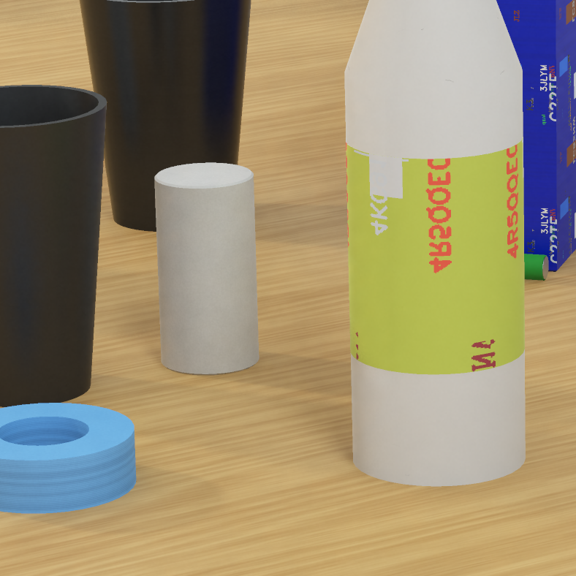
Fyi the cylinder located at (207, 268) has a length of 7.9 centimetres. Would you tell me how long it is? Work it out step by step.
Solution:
True size ≈ 7.9 cm (your figure)
No estimate is needed, so the answer is 7.9 cm.
